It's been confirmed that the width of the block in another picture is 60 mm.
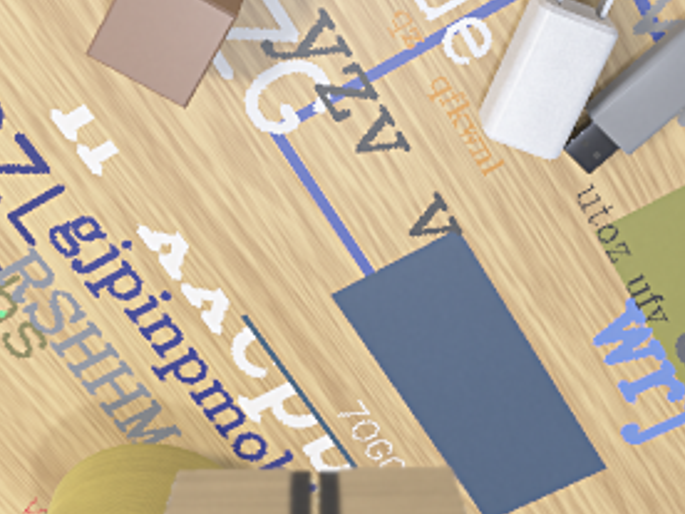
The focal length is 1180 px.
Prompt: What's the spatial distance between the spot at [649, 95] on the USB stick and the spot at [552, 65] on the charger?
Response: Measured point to point, the spot at [649, 95] on the USB stick and the spot at [552, 65] on the charger are 34 mm apart.

